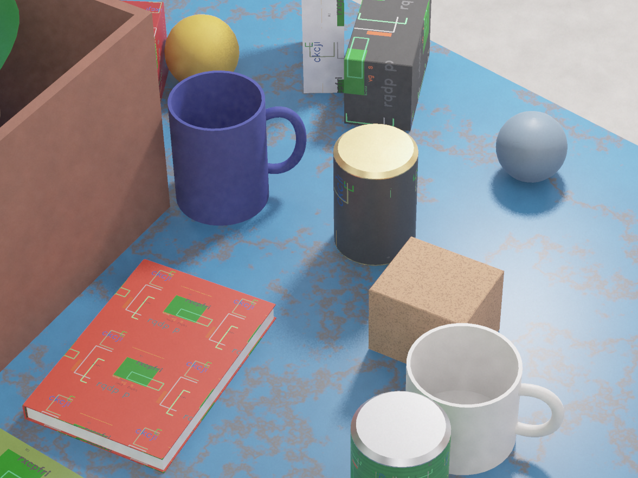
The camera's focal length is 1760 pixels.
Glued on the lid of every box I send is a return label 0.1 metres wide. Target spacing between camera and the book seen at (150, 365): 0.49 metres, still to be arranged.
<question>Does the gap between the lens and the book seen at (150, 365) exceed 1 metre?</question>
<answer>yes</answer>
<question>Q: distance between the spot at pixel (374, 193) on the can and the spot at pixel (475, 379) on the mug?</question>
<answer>about 0.19 metres</answer>
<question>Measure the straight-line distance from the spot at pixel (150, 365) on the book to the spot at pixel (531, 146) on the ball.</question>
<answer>about 0.41 metres</answer>
